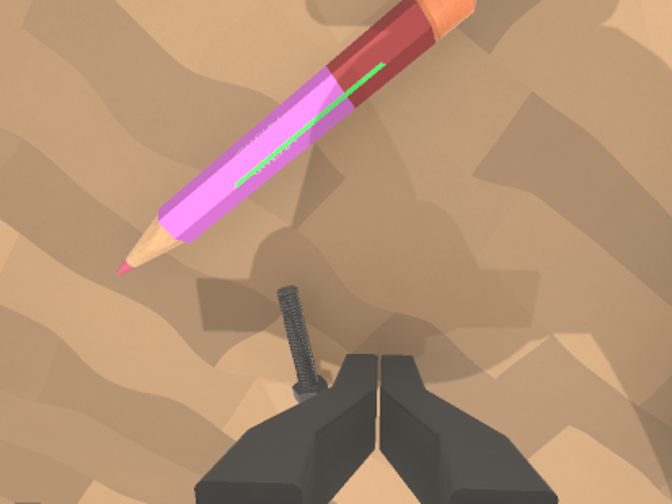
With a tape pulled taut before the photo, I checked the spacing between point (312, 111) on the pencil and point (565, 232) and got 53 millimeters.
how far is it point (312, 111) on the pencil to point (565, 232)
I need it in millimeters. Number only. 53
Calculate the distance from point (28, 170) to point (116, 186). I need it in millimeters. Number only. 16
